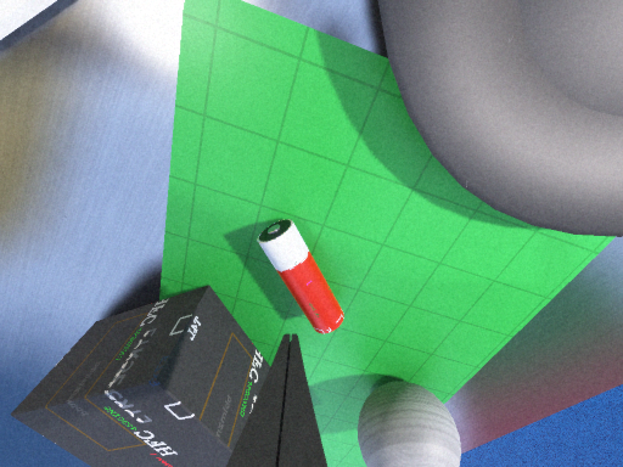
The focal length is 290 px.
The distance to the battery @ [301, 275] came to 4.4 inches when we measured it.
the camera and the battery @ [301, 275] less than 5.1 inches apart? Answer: yes
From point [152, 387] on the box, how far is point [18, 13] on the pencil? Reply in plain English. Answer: Straight line: 4.7 inches.
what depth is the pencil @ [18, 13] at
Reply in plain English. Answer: The camera is 3.3 inches from the pencil @ [18, 13].
